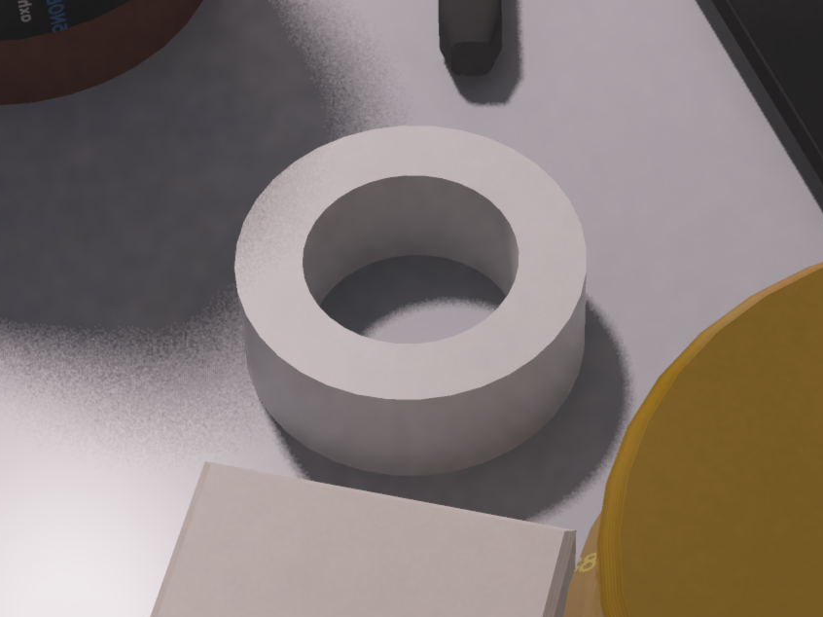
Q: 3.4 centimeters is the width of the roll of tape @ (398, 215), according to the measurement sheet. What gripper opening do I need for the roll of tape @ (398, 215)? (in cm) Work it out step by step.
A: Real span ≈ 3.4 cm (as stated)
So the width is 3.4 cm.
